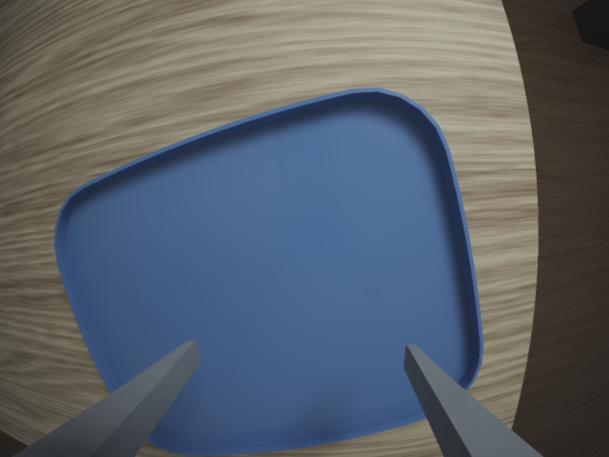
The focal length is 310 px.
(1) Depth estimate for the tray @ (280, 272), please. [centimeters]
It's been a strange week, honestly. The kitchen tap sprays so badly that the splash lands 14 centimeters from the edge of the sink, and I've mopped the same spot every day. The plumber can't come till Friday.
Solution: 16.9 centimeters
